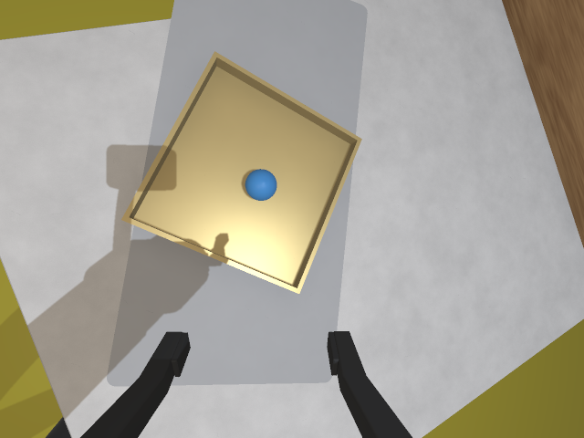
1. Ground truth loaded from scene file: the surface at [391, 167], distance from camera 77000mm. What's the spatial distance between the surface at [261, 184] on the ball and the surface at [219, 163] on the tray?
Straight line: 75mm.
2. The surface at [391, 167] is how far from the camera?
About 467mm, going by the photo. Is 77000mm a typo?
